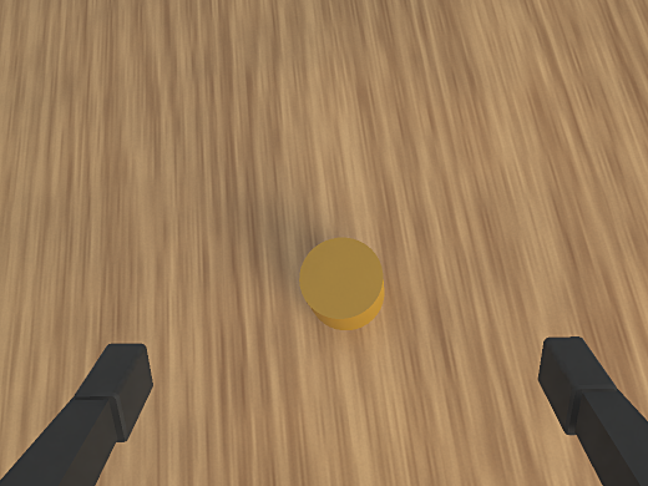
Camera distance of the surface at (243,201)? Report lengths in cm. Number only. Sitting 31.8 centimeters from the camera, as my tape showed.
31.8
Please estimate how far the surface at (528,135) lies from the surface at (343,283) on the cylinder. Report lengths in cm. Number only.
14.4
